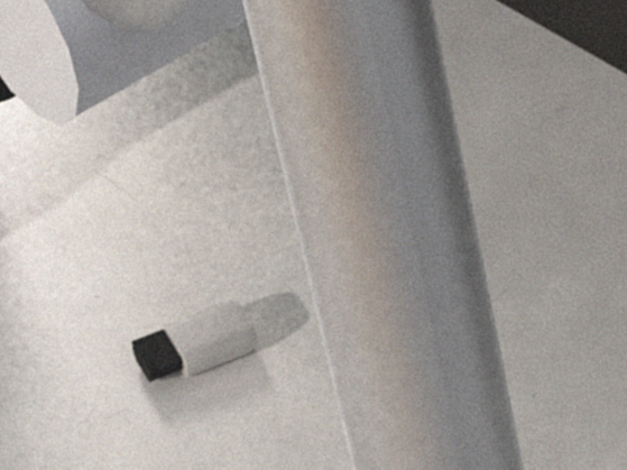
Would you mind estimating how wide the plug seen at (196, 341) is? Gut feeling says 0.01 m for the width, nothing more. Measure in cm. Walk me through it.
Distance from the camera ≈ 159.6 cm
Opposite edges: (185, 318), (205, 369)
Size in the image = √((205 - 185)² + (369 - 318)²) = 55 px
Focal length ≈ 3230 px
Physical size = distance from the camera · size in the image / focal length = 159.6 · 55 / 3230 = 2.7 cm
